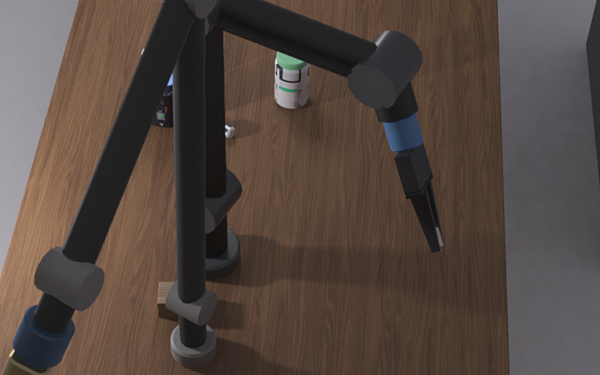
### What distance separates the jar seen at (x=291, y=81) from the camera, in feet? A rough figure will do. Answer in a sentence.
I'd say 9 ft.

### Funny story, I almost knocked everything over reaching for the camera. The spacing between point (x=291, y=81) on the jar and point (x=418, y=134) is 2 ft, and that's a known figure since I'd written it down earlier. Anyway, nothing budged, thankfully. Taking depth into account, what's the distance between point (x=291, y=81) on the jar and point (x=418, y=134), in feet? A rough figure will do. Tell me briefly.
2 ft, as you mentioned.

